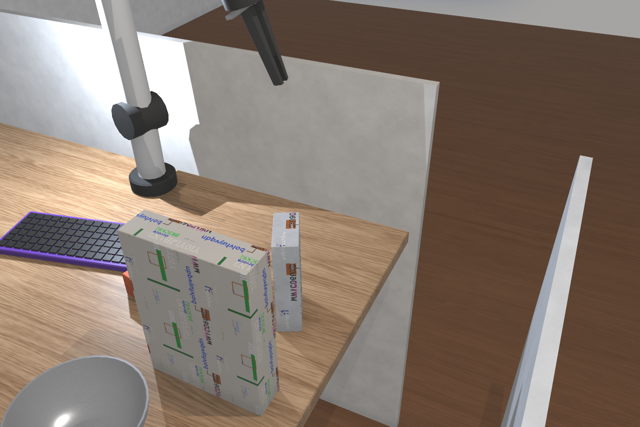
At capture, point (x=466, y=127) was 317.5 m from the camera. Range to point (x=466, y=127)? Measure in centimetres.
I think there's been a mix-up: it looks like 317.5 cm, not 317.5 m.
